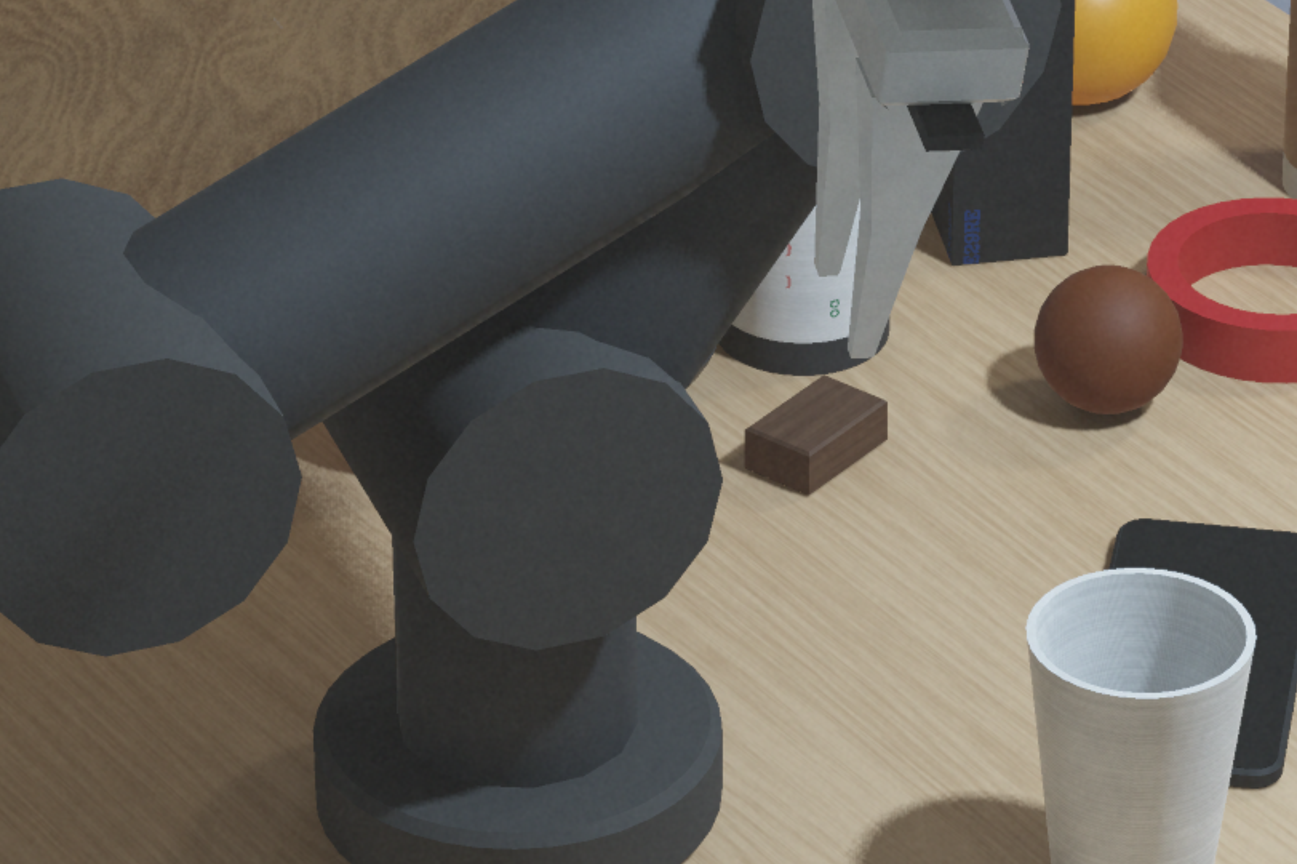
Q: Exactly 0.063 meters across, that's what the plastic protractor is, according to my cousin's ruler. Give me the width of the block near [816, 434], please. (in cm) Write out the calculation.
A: Distance ≈ 250.9 cm
Opposite edges: (790, 399), (841, 470)
Apparent span = √((841 − 790)² + (470 − 399)²) = 87 px
Focal length ≈ 6670 px
True span = distance × apparent span / focal length = 250.9 × 87 / 6670 = 3.3 cm
